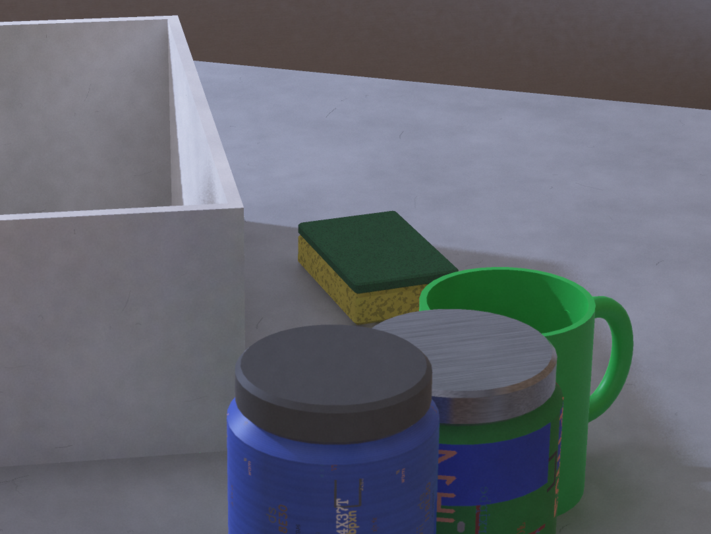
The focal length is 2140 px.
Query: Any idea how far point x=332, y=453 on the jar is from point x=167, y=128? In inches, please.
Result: About 21.1 inches.
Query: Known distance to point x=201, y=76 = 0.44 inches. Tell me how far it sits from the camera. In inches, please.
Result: It looks closer to 58.9 inches, so I'd double-check that 0.44 inches.
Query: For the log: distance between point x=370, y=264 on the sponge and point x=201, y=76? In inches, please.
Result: About 16 inches.
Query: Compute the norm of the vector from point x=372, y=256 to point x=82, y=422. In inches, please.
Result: About 9 inches.
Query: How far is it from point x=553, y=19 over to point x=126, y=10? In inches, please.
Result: About 33.3 inches.
